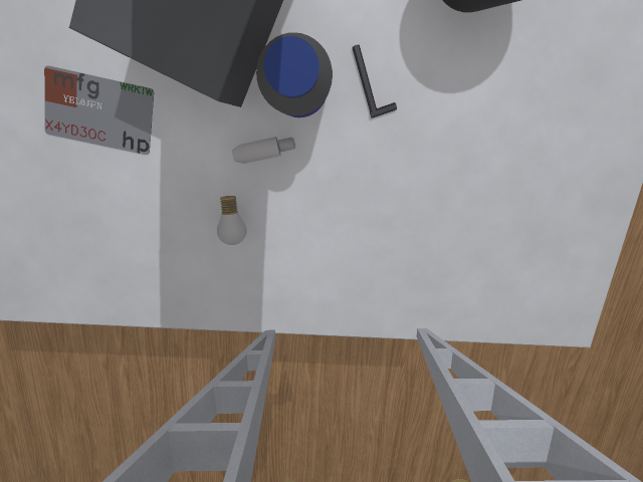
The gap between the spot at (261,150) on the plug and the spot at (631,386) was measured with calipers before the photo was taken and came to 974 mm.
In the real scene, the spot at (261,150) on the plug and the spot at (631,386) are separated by 974 mm, point to point.
